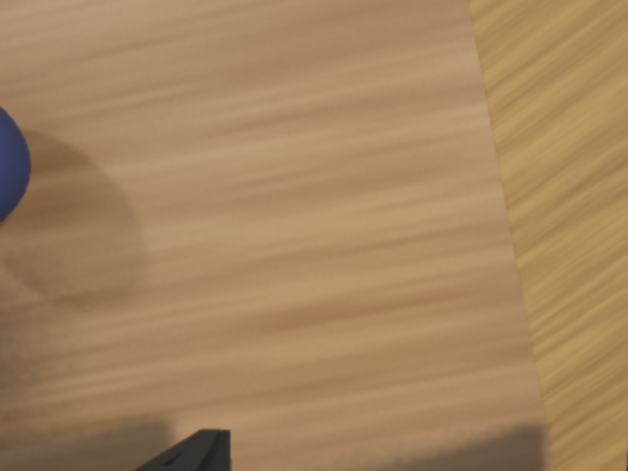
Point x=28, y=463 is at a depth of 153 millimeters.
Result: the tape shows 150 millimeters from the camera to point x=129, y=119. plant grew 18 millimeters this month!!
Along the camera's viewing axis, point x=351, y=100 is 141 millimeters out.
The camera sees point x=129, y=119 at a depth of 150 millimeters.
